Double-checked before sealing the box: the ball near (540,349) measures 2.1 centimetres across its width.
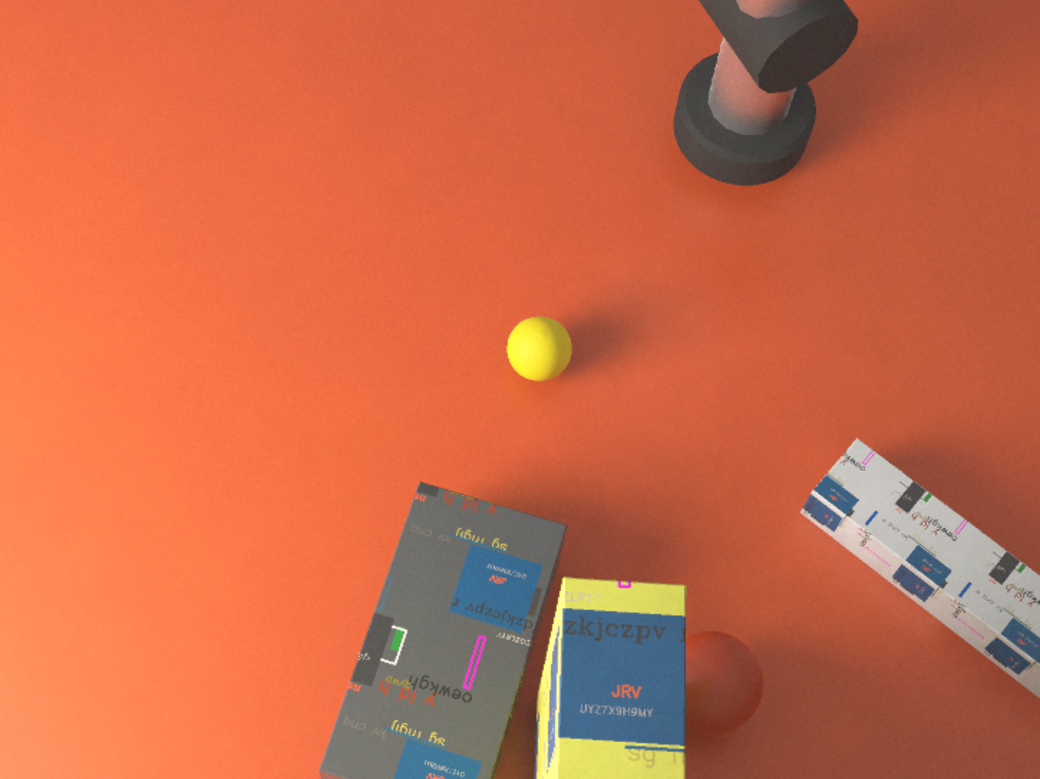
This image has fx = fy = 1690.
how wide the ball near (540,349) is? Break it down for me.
Physical size ~ 2.1 cm (as stated)
So the width is 2.1 cm.
